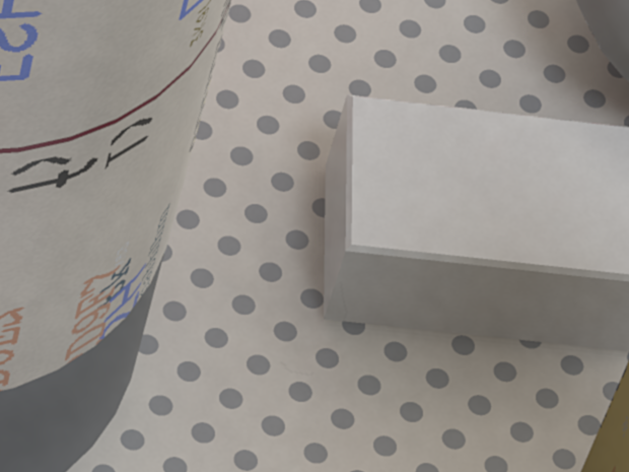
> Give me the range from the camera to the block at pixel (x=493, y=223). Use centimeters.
About 75.8 centimeters.
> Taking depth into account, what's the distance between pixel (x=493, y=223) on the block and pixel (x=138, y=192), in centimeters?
About 9.9 centimeters.
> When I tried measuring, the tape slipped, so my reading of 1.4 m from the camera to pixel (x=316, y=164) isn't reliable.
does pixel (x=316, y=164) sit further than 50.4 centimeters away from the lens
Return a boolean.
True
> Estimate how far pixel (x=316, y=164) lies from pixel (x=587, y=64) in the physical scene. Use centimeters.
About 5.7 centimeters.
